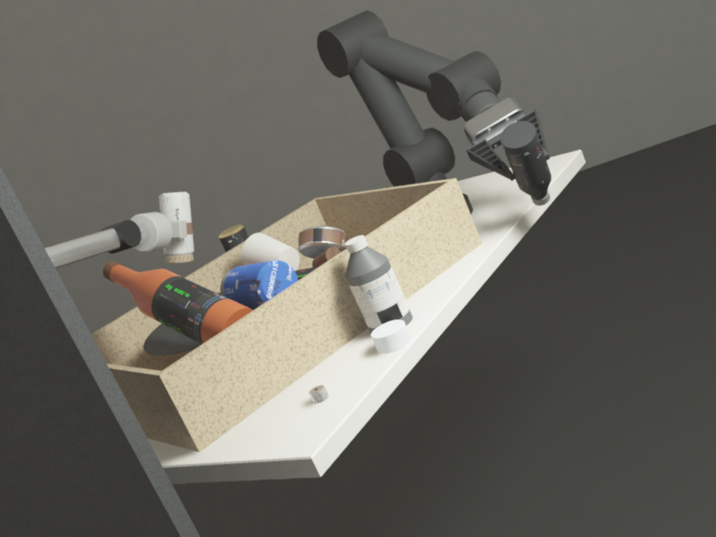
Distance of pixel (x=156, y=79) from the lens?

Approx. 487 centimetres.

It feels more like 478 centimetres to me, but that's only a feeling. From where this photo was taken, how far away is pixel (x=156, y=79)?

Approx. 487 centimetres.

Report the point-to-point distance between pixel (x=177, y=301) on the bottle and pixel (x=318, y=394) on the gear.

Approx. 28 centimetres.

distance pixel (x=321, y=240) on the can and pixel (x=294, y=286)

Approx. 28 centimetres.

